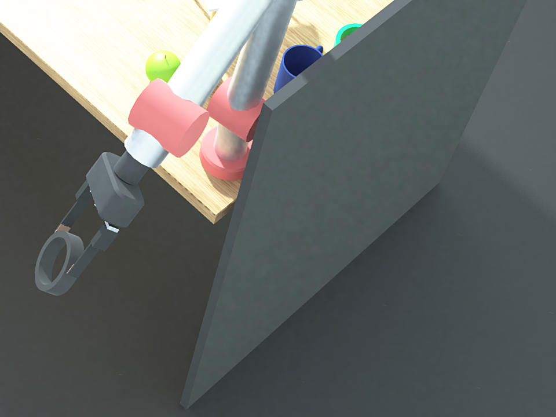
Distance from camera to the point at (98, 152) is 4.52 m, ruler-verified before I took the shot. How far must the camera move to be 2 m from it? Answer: Going by the figure you gave, it's 2.52 m.
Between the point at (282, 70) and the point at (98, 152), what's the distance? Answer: 1.17 m
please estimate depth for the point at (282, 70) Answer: It's 3.5 m away.
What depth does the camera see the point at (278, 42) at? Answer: 3.1 m.
